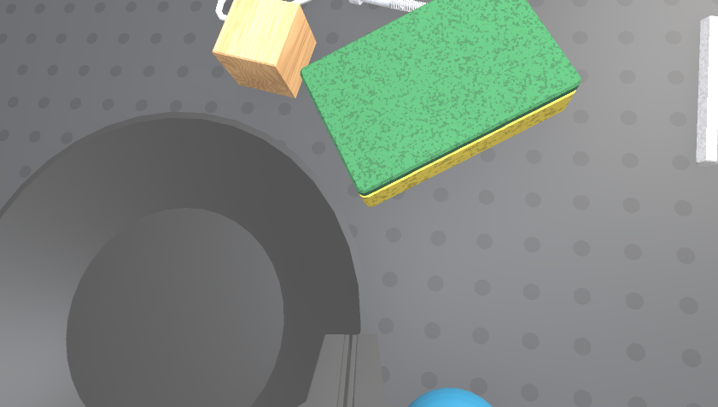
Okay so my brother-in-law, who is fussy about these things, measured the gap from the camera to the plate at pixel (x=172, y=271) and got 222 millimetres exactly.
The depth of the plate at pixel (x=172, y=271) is 222 millimetres.
